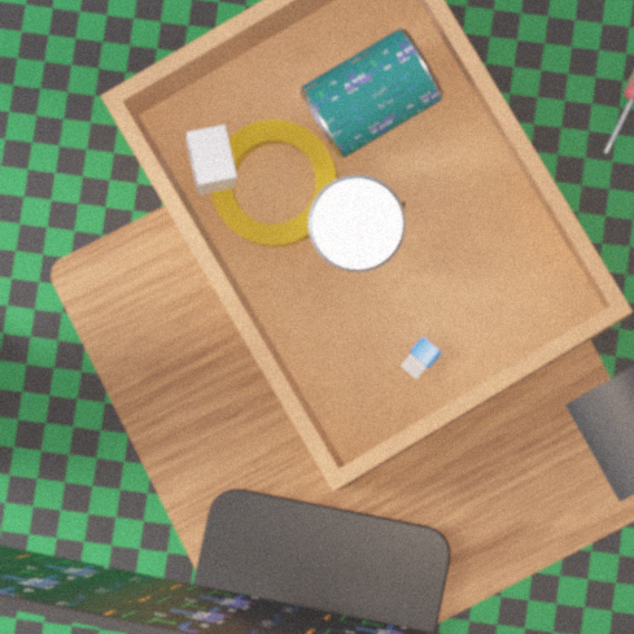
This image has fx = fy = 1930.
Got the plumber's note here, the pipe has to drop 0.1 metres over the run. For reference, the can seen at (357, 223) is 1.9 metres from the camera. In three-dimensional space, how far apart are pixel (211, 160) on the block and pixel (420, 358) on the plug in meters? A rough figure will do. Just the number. 0.3
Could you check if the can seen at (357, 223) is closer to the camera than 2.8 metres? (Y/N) Y.
